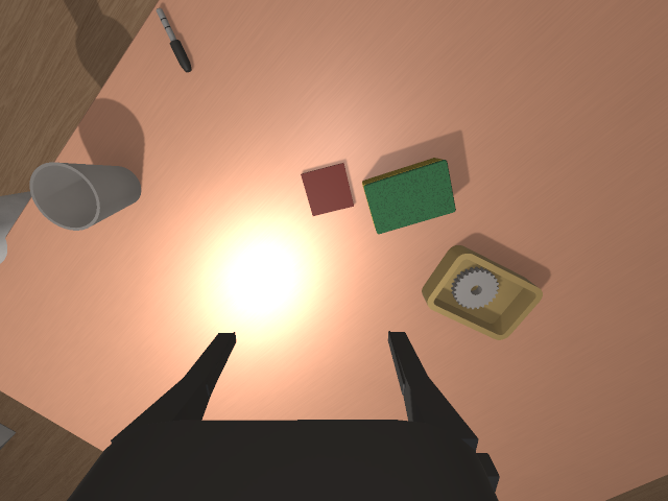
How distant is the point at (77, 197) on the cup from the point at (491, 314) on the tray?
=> Approximately 53.5 cm.
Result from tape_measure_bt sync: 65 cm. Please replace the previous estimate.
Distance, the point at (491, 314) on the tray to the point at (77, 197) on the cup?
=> 65 cm.
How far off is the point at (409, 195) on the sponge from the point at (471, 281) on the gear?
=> Approximately 18.3 cm.
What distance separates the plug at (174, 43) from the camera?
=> Approximately 36 cm.
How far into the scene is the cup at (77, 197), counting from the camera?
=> Approximately 39.8 cm.
